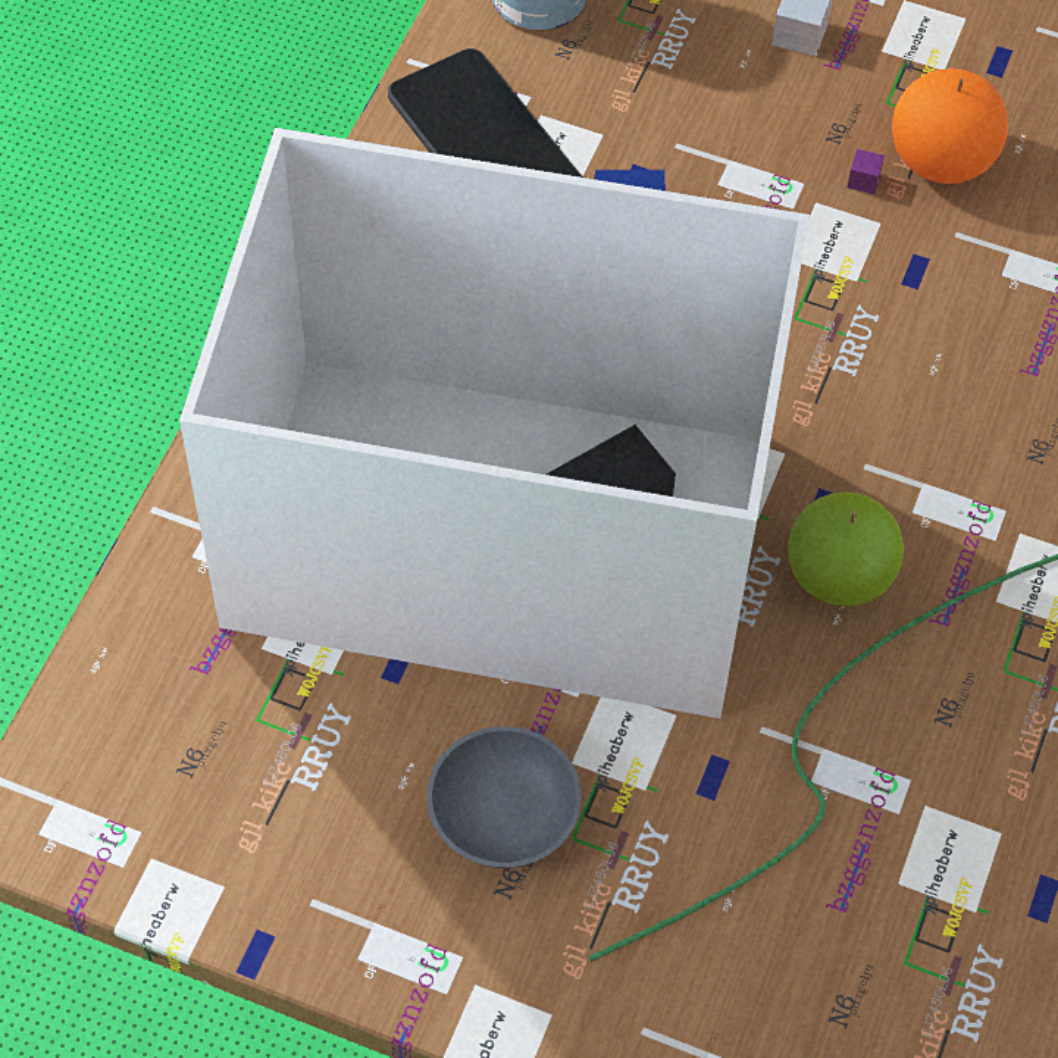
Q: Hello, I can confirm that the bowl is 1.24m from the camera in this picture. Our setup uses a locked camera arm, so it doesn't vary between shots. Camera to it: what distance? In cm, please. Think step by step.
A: Depth: about 124.0 cm (given)
Answer: 124.0 cm
